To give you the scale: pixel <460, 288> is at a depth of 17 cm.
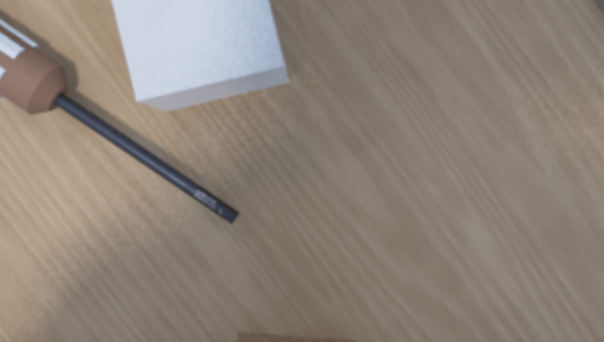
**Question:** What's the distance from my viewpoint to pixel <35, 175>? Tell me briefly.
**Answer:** Depth: 17.2 cm.

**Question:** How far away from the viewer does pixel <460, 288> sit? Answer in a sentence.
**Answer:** The stated value is 17 cm.

